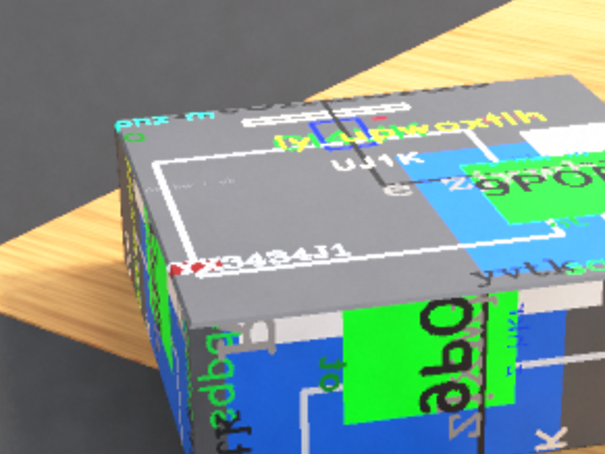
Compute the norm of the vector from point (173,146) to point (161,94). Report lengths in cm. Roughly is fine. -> approximately 17 cm
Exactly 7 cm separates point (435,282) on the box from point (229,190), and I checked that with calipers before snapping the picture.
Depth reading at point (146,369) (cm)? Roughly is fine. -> approximately 42 cm
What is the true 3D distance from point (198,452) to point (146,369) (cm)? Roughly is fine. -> approximately 6 cm
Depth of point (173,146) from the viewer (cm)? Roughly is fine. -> approximately 44 cm
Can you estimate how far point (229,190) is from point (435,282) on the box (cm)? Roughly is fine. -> 7 cm
